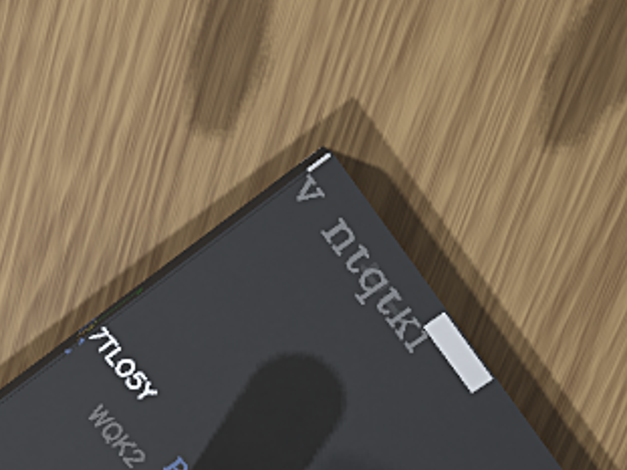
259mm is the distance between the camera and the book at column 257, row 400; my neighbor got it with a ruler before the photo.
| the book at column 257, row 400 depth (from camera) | 259mm |
